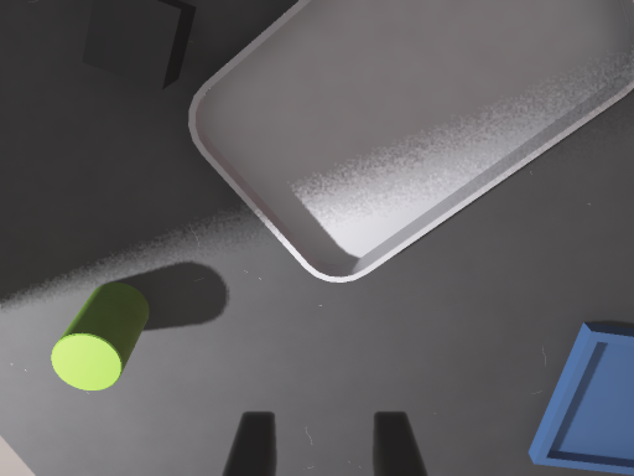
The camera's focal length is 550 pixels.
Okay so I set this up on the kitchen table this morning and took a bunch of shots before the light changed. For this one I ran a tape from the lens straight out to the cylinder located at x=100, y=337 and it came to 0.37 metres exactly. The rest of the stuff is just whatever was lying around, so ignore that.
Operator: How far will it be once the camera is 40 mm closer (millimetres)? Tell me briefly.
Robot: Going by the figure you gave, it's 330 mm.
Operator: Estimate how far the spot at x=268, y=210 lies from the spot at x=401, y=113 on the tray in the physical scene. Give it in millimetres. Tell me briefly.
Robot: Straight line: 117 mm.
